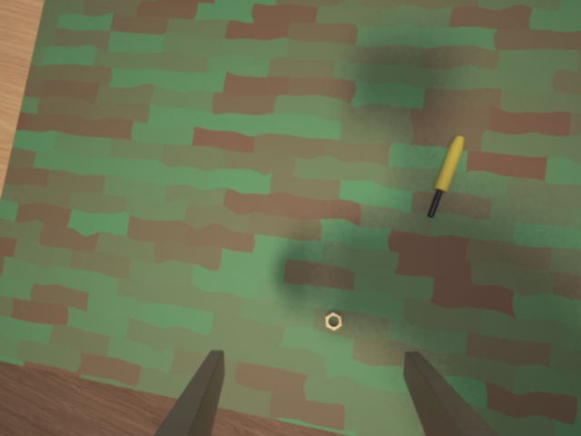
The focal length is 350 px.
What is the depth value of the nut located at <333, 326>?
Seen from the camera, the nut located at <333, 326> lies at a depth of 224 mm.
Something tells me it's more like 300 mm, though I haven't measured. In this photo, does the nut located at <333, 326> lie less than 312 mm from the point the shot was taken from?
Yes
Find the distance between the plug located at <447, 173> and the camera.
The distance from the camera to the plug located at <447, 173> is 221 mm.
